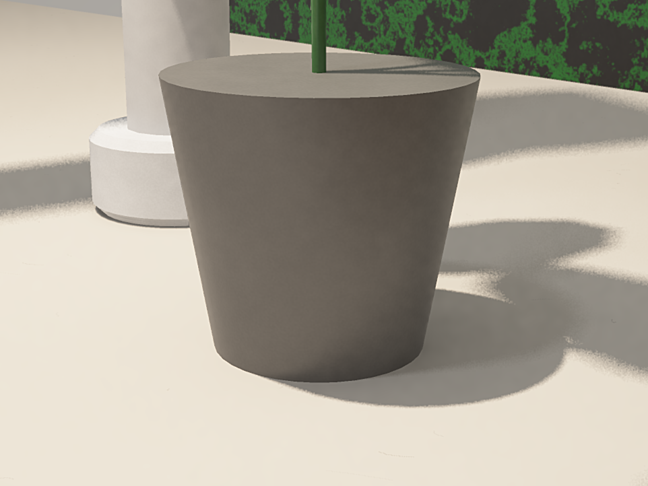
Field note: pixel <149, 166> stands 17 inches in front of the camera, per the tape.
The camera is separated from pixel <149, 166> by 17 inches.
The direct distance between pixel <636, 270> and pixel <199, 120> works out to 7 inches.
